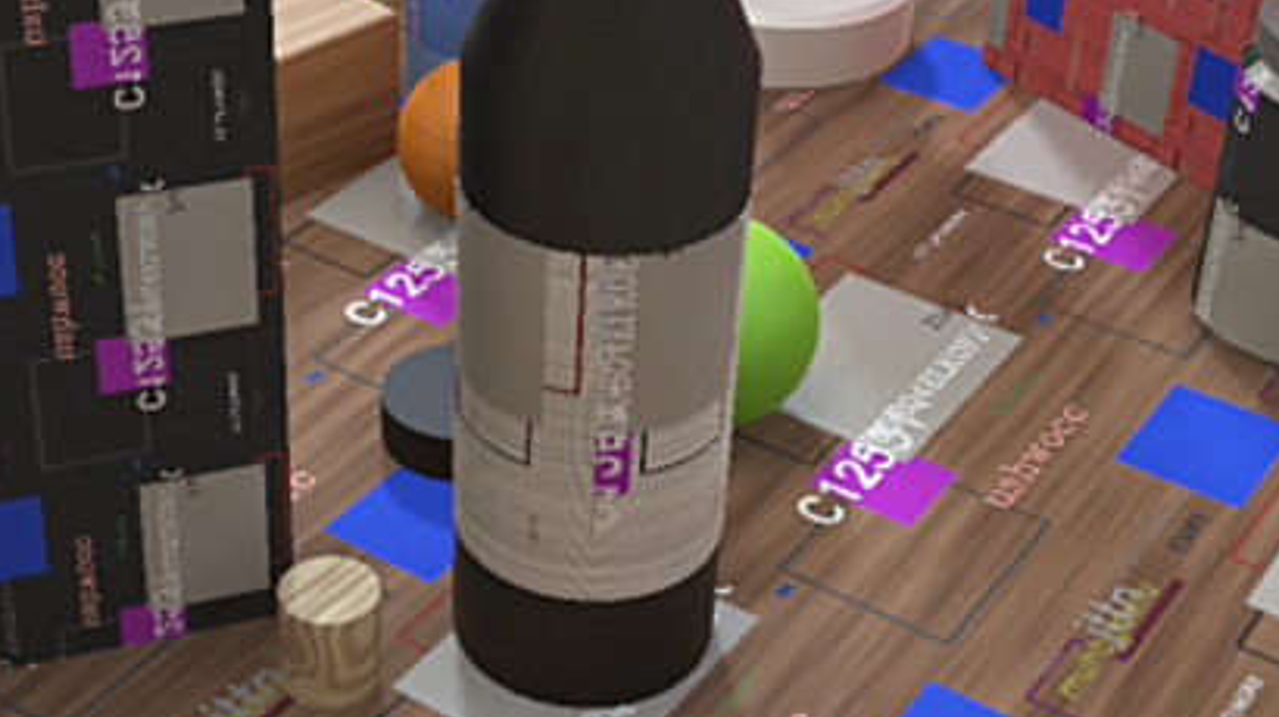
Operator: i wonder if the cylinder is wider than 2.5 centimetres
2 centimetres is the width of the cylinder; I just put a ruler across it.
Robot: no
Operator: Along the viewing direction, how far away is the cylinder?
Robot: Depth: 47.1 centimetres.
